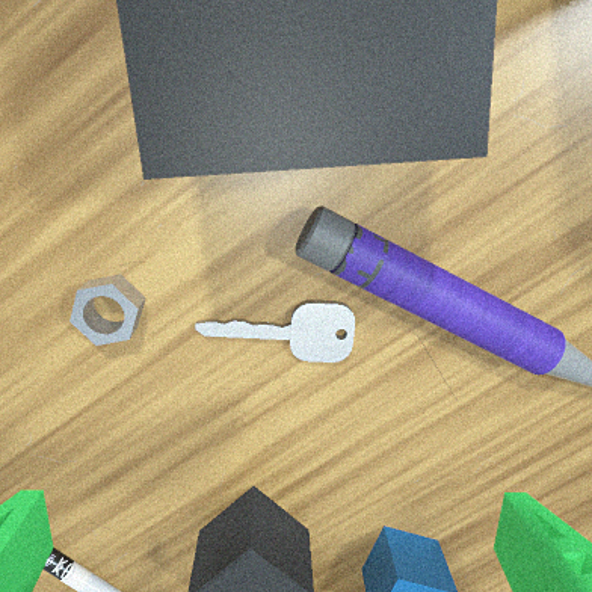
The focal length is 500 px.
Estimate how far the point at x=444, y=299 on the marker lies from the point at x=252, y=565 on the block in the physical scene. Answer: I get 4.2 in.
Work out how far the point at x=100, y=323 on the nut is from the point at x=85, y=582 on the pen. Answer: 4.4 in or so.
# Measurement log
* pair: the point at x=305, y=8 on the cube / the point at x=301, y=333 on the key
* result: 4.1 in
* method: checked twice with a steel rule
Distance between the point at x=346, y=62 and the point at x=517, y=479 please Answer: It comes to 6.9 in.
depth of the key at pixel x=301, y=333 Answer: 6.5 in.
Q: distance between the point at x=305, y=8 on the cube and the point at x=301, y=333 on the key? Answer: It comes to 4.1 in.
